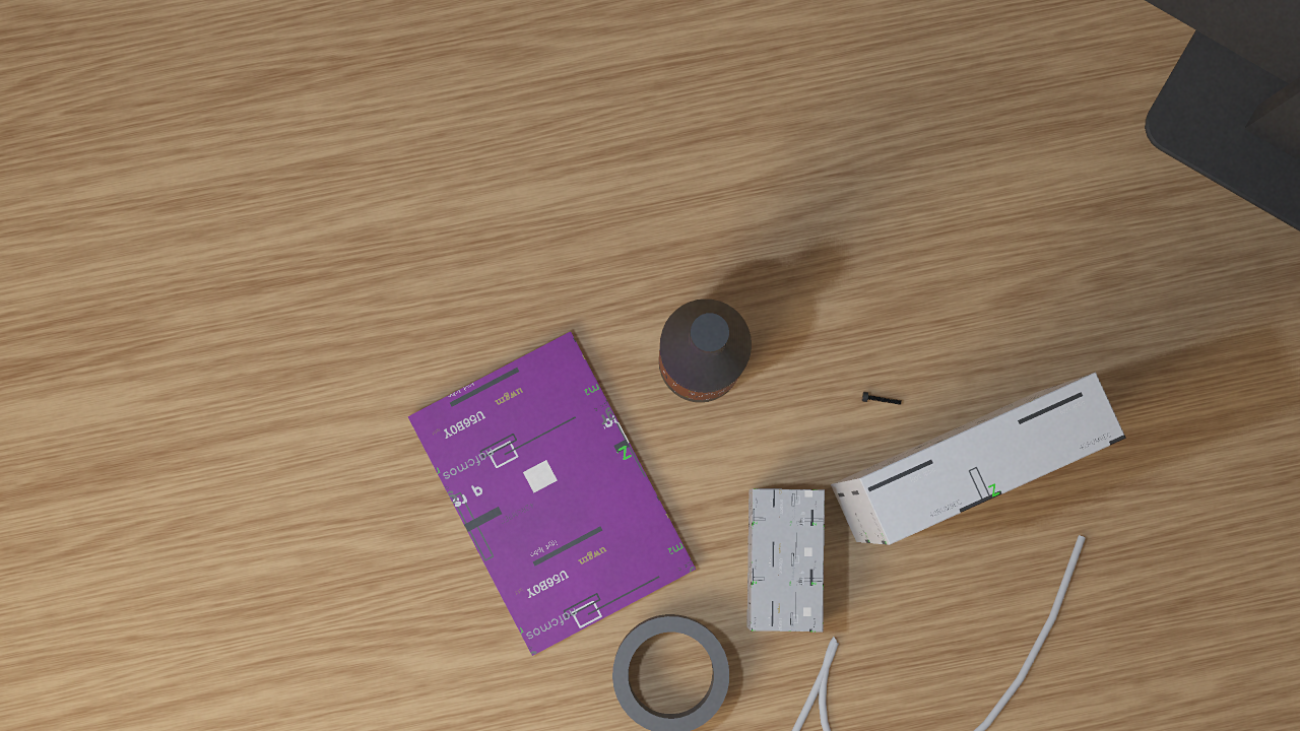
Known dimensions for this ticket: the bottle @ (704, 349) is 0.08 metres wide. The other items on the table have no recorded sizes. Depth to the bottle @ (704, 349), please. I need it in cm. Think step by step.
Real span = 8.0 cm, as given
Opposite edges: (659, 350), (751, 350)
Span in the image = 751 - 659 = 92 px
Focal length ≈ 2180 px
Distance = focal length * real span / span in the image = 2180 * 8.0 / 92 = 189.6 cm
